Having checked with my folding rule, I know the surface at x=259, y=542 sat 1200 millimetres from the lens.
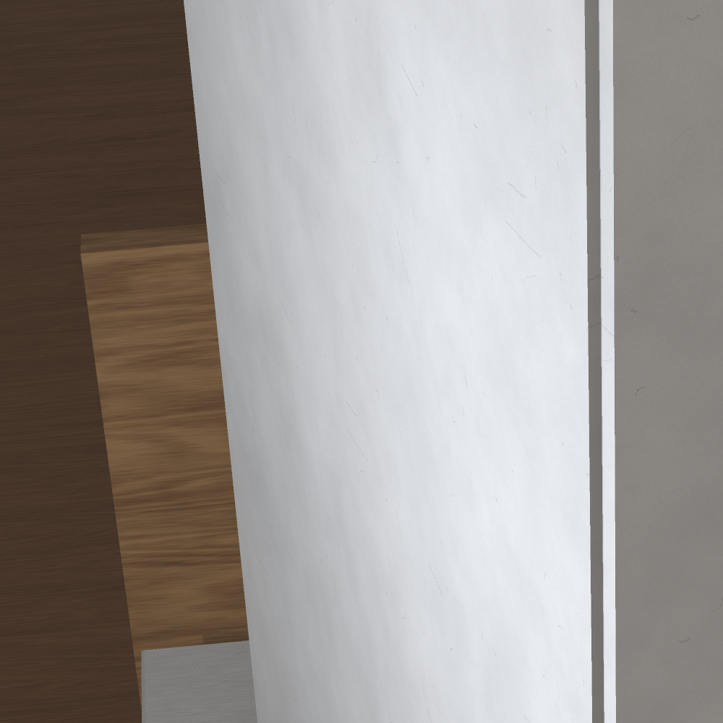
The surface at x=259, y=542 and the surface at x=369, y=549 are 237 millimetres apart.
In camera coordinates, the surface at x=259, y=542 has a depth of 1200 millimetres.
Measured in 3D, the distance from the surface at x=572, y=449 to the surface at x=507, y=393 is 54 millimetres.
